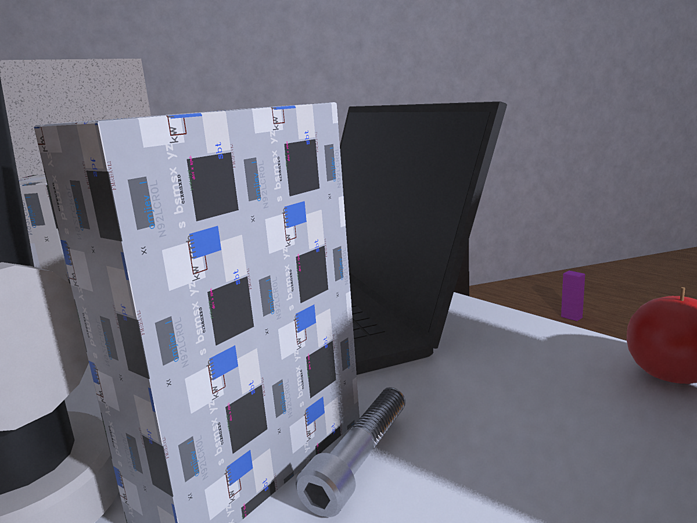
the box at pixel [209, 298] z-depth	27 centimeters
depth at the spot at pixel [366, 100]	268.2 centimeters
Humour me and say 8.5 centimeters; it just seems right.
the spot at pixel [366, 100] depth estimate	268.2 centimeters
